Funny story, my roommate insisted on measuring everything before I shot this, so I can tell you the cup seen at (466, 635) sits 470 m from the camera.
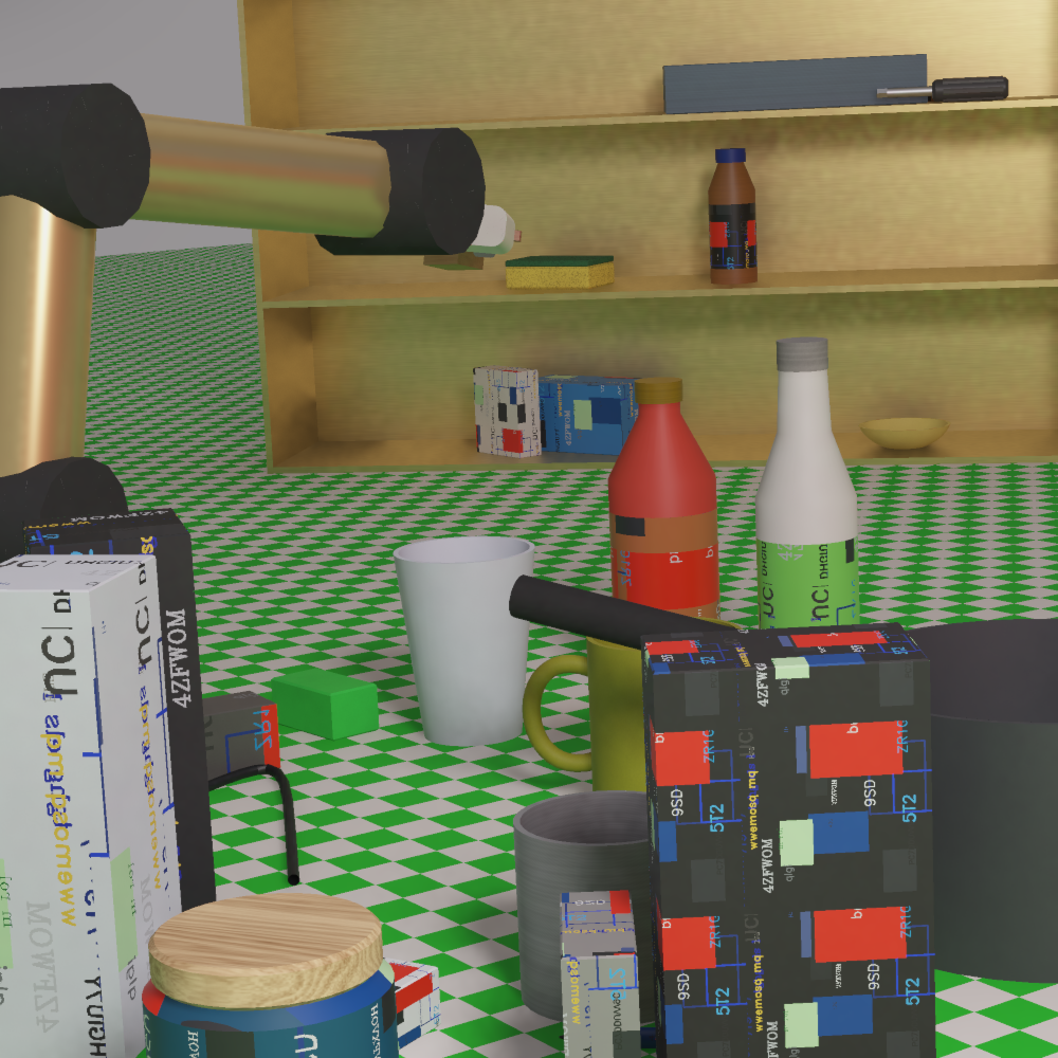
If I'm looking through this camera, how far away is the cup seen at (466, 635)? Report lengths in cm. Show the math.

470 m can't be right, so I'll go by the picture.
Real span: about 13.3 cm
Edges: (464, 536), (464, 745)
Apparent span = 745 - 536 = 209 px
Focal length: about 2490 px
Distance = focal length * real span / apparent span = 2490 * 13.3 / 209 = 158.5 cm
